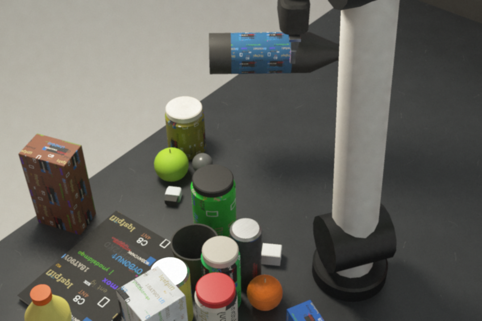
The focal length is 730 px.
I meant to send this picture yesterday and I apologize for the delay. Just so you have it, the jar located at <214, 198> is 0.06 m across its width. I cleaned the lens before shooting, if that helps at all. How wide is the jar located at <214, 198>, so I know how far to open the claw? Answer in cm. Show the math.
Physical span = 6.0 cm, as given
No estimate is needed, so the answer is 6.0 cm.
